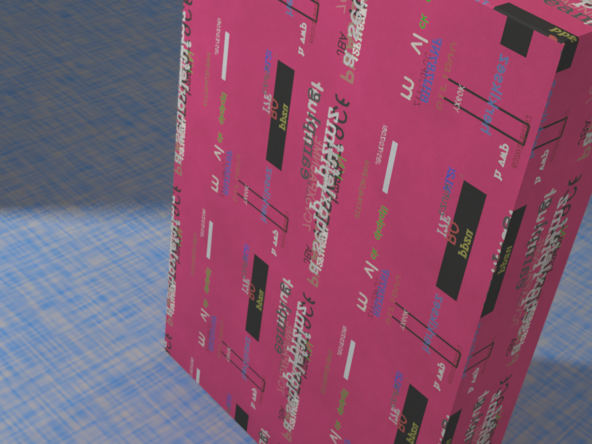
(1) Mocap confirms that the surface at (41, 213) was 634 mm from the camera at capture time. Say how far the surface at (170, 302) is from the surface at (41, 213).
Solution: 156 mm.
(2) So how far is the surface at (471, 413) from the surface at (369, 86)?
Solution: 139 mm.
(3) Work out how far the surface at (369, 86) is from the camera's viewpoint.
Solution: 354 mm.
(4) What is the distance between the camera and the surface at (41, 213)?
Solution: 634 mm.
